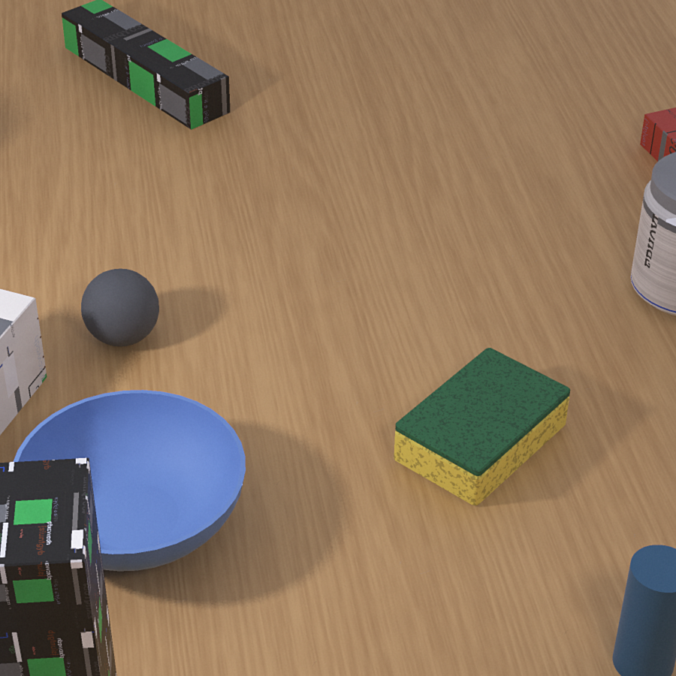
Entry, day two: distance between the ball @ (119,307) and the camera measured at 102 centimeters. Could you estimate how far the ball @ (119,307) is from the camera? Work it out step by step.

Distance = 102.0 cm (your figure)
There's nothing to calculate: the depth is 102.0 cm.
